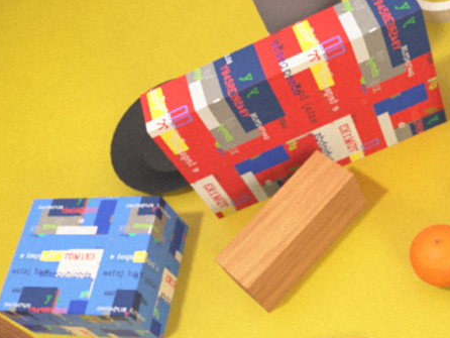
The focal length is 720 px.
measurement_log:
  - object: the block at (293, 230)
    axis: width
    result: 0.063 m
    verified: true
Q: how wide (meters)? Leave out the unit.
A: 0.063
